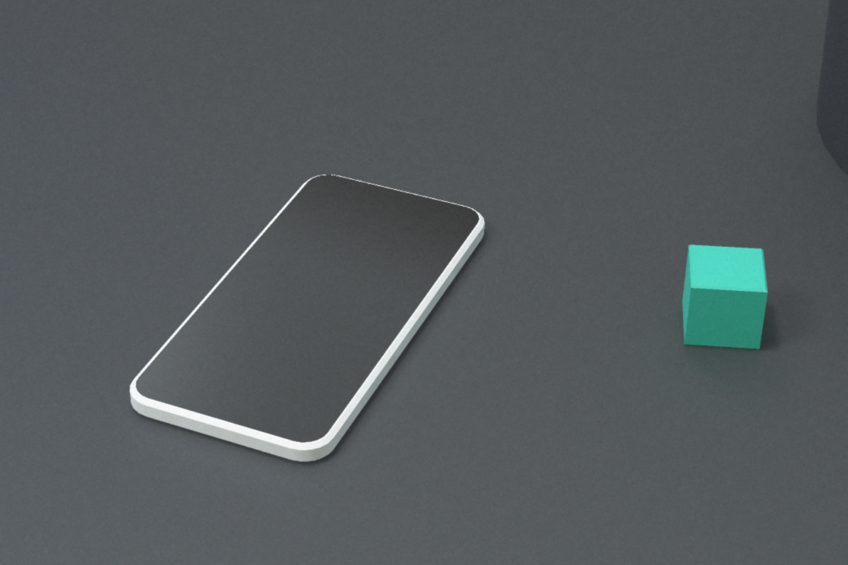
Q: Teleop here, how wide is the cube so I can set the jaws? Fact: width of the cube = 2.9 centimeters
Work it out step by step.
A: True span ≈ 2.9 cm (as stated)
No estimate is needed, so the answer is 2.9 cm.
